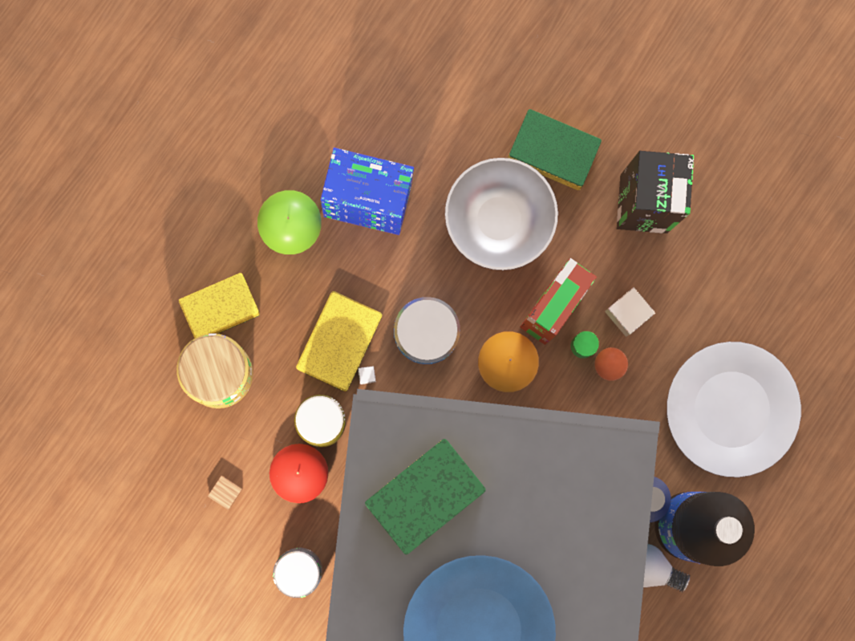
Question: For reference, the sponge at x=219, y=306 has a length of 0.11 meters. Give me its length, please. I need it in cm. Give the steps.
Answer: Real span ≈ 11.0 cm (your figure)
Answer: 11.0 cm
